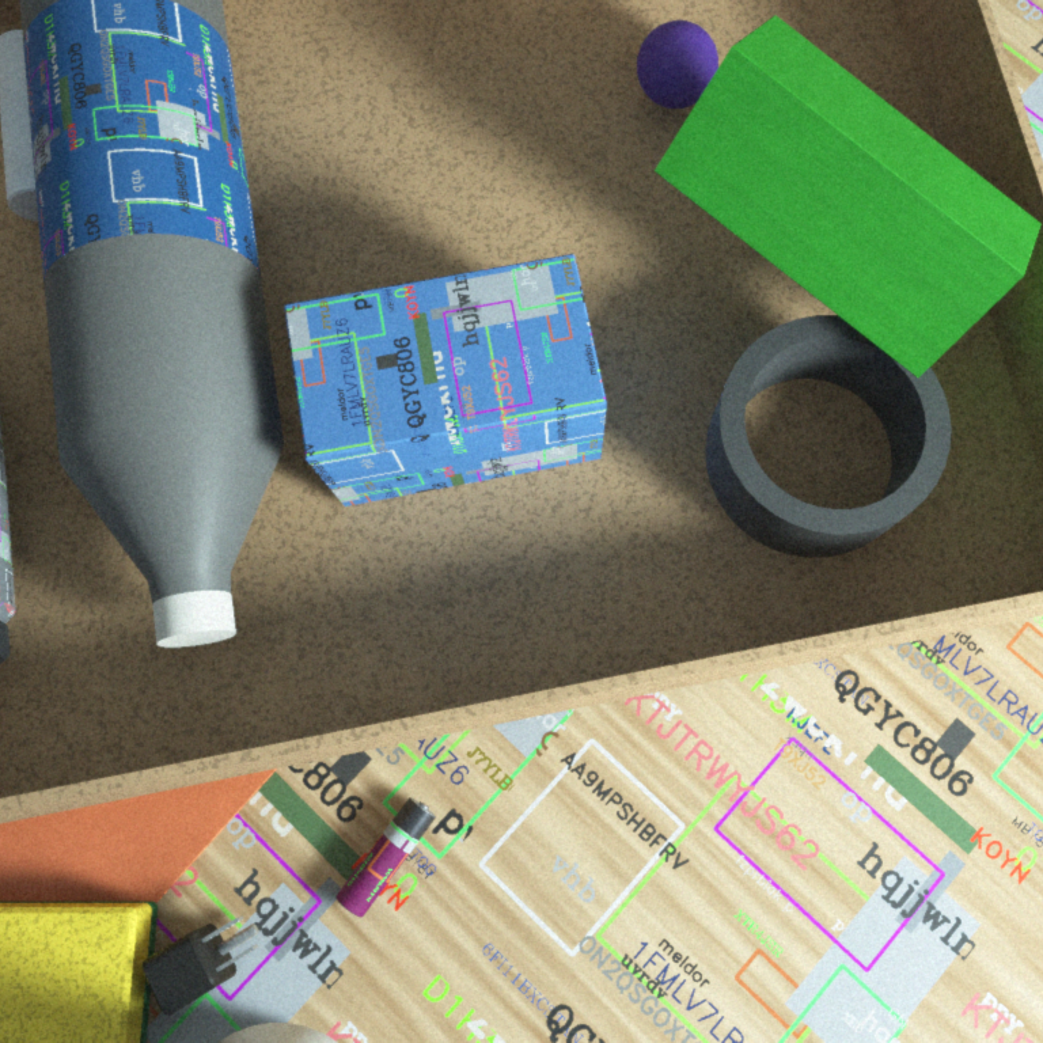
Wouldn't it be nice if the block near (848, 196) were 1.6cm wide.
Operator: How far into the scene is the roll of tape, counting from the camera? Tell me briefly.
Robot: The camera is 47.1cm from the roll of tape.
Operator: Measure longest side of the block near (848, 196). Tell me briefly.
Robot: Estimated 13.8cm.
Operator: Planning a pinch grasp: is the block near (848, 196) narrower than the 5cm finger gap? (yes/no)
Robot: no
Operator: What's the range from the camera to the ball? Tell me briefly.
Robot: Around 49.1cm.
